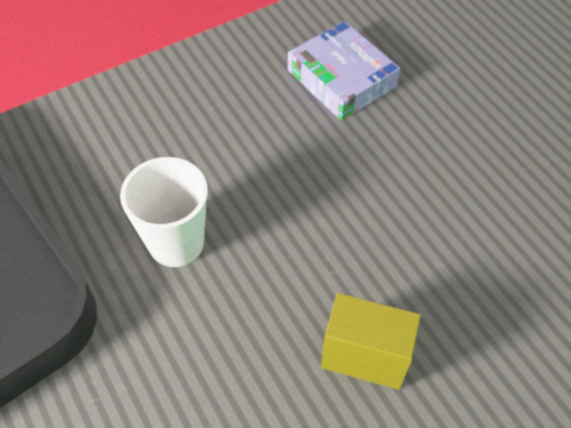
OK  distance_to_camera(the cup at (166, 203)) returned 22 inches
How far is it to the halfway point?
11 inches
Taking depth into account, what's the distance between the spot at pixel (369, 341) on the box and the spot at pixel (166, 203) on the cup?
About 7.8 inches
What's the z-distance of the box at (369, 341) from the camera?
About 18.2 inches
